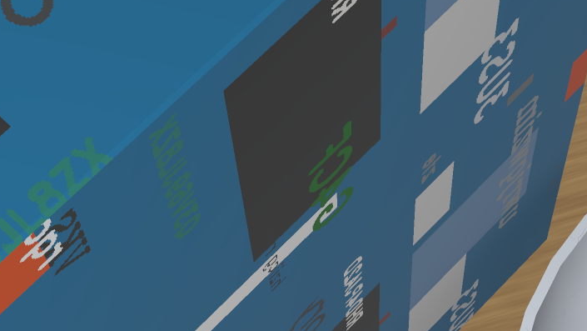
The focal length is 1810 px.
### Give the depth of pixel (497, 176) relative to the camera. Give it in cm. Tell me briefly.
The camera sees pixel (497, 176) at a depth of 44.3 cm.

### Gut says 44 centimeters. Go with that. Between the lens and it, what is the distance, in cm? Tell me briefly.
The distance between the lens and pixel (497, 176) is 44.3 cm.

